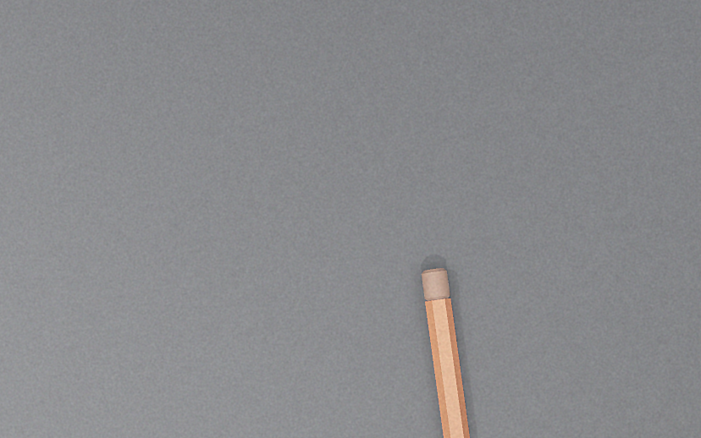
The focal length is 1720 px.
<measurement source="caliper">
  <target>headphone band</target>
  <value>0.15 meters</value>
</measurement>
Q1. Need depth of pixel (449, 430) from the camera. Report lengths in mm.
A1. 542

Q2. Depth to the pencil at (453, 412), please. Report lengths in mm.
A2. 542

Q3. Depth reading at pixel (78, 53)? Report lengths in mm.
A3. 558

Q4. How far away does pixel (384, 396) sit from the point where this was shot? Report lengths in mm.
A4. 550

